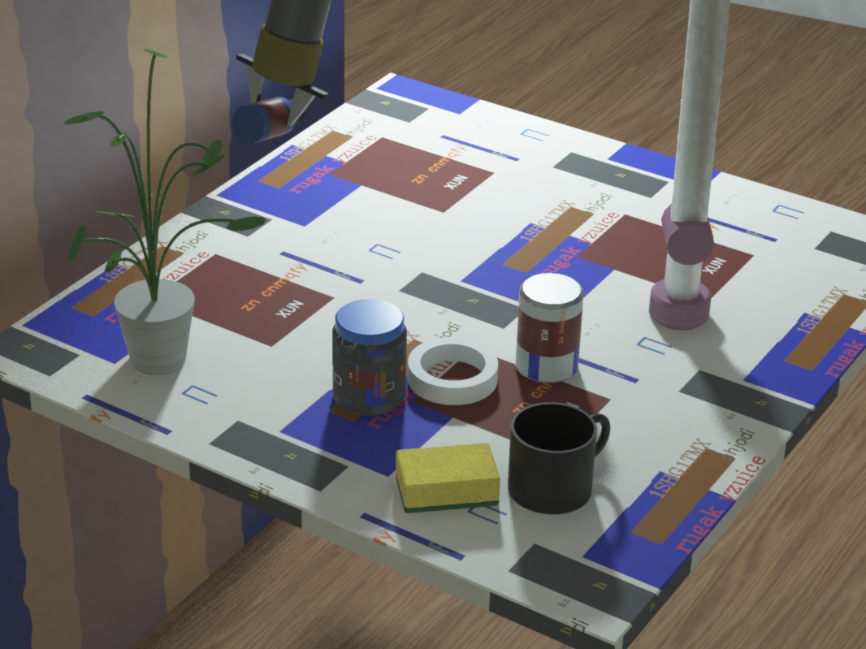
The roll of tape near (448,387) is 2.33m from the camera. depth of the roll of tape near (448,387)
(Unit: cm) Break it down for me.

Depth: about 233.0 cm (as stated)
Answer: 233.0 cm
